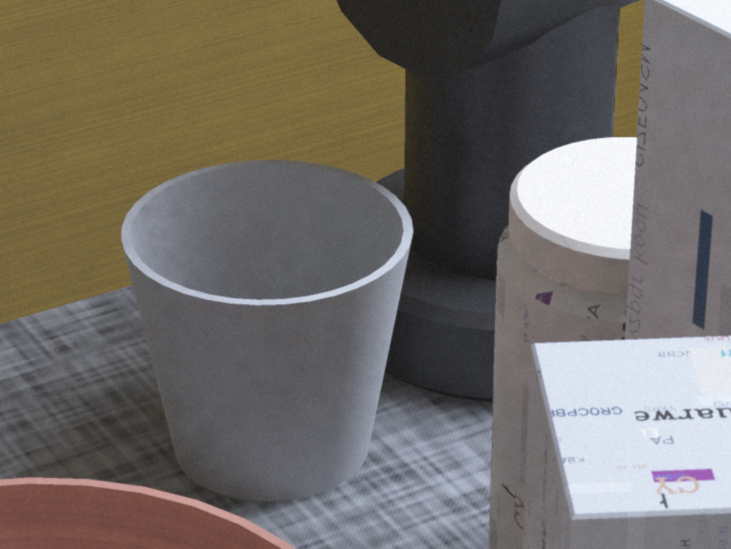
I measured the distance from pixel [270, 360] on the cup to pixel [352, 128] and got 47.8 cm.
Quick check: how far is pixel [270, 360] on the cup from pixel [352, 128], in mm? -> Based on your figure, 478 mm.
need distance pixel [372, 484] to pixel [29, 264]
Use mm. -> Straight line: 397 mm.
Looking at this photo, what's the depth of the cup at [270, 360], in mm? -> The depth is 824 mm.
